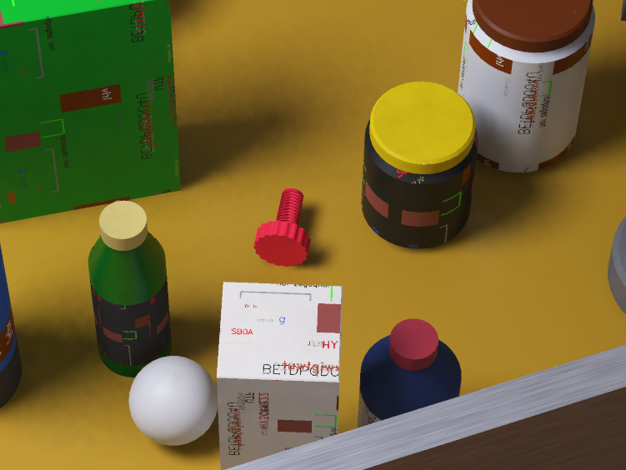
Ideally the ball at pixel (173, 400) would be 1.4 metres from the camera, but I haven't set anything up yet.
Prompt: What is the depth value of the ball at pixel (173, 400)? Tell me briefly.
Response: Maybe 1.46 metres.

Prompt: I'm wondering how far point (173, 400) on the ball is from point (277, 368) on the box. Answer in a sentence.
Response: They're about 0.16 metres apart.

